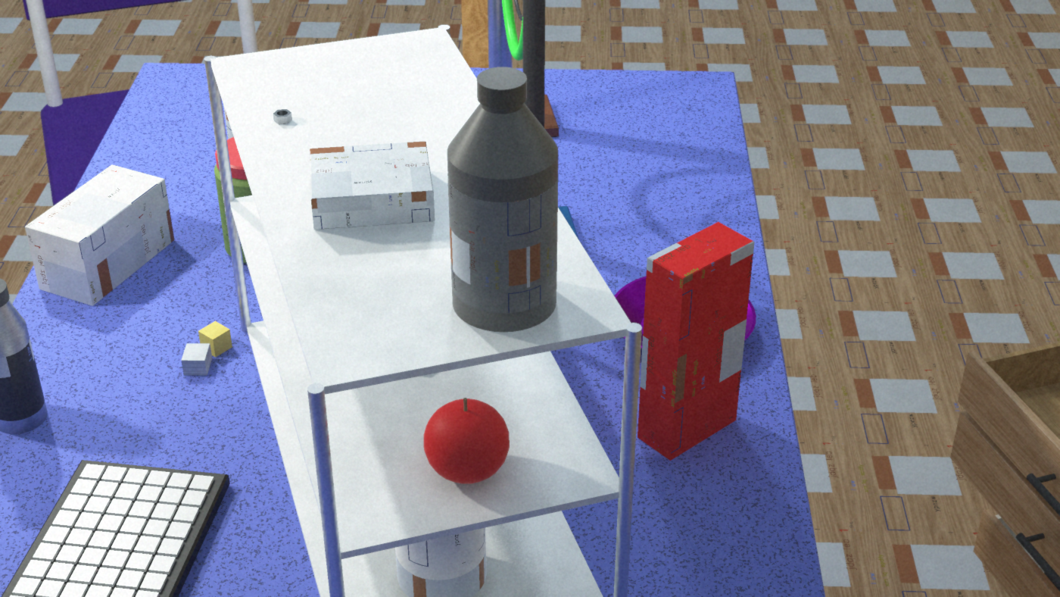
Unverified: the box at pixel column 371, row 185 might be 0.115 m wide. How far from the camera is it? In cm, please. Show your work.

Actual span ≈ 8.6 cm
Endpoints: (310, 189), (432, 181)
Span in the image = √((432 - 310)² + (189 - 181)²) = 122 px
Focal length ≈ 1490 px
Depth = focal length · actual span / span in the image = 1490 · 8.6 / 122 = 105.0 cm
